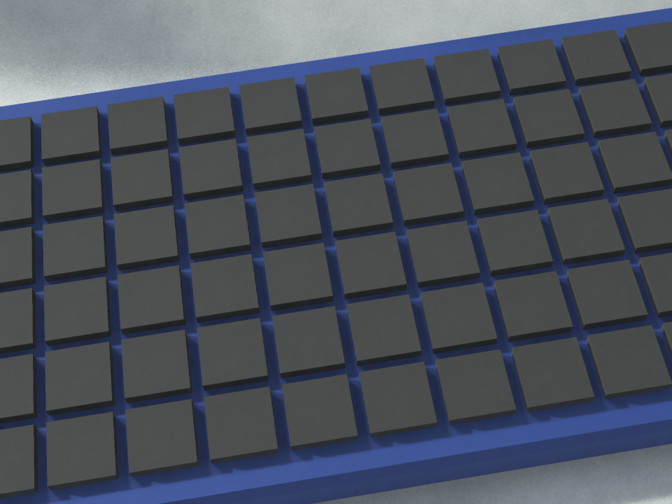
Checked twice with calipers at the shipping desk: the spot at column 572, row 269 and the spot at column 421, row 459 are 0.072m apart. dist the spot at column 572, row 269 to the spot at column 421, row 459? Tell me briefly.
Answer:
I get 0.072m.
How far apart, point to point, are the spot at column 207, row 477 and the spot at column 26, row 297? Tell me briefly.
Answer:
Straight line: 0.078m.
